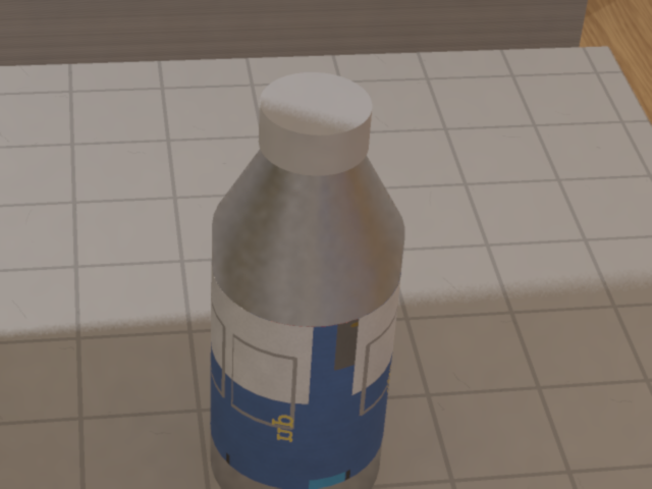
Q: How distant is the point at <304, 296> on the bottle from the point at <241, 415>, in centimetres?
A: about 5.5 centimeters
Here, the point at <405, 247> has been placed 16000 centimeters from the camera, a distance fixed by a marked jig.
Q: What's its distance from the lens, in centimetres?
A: 16000 centimeters can't be right. It looks like about 57.5 centimeters.
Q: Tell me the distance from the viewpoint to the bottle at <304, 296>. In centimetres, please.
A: about 40.9 centimeters
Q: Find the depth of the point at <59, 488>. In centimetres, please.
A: about 47.2 centimeters
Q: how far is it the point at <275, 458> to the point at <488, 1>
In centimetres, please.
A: about 36.5 centimeters
